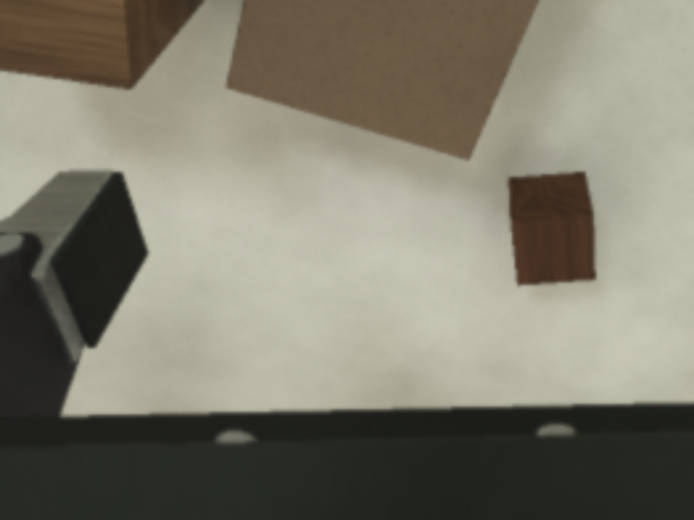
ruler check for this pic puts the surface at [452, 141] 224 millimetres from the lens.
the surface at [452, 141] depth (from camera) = 224 millimetres
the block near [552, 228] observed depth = 256 millimetres
